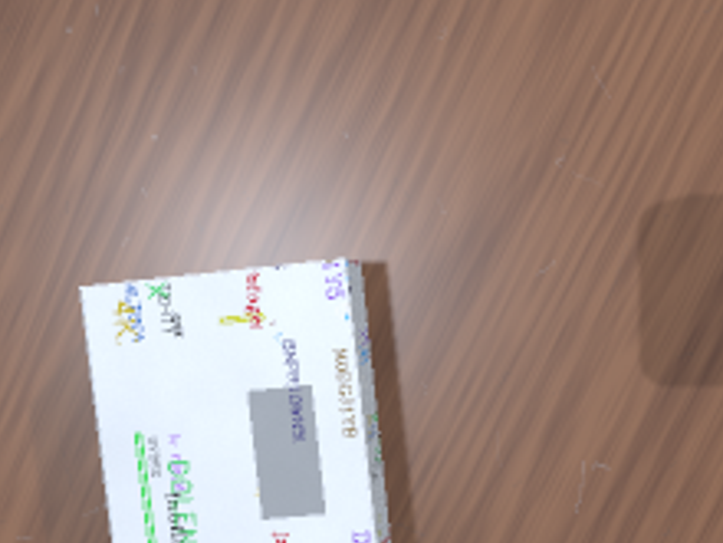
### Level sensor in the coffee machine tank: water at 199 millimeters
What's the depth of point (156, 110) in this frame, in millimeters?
277 millimeters

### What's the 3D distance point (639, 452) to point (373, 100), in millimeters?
112 millimeters

